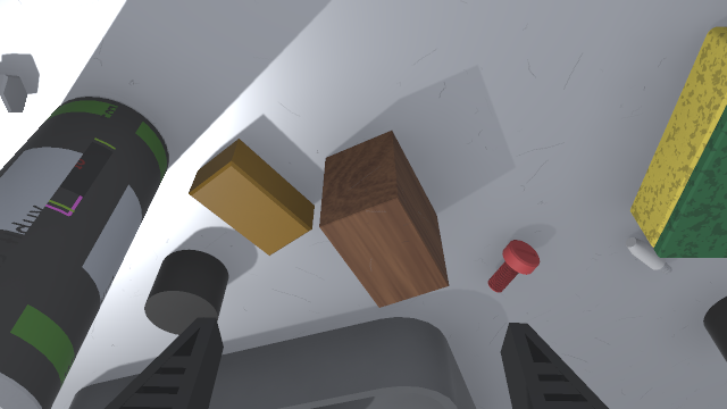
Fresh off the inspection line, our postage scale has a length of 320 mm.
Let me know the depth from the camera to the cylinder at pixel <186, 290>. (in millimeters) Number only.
264
